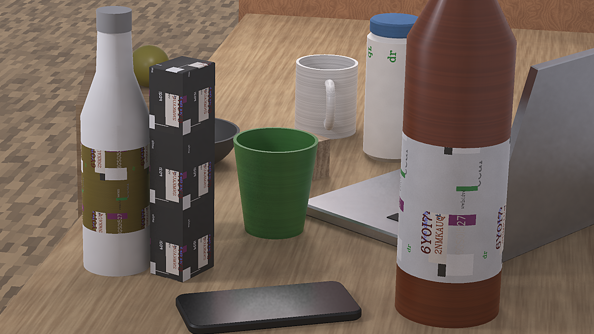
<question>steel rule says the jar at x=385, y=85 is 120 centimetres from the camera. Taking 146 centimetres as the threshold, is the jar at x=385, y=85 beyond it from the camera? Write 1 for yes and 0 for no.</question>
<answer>0</answer>
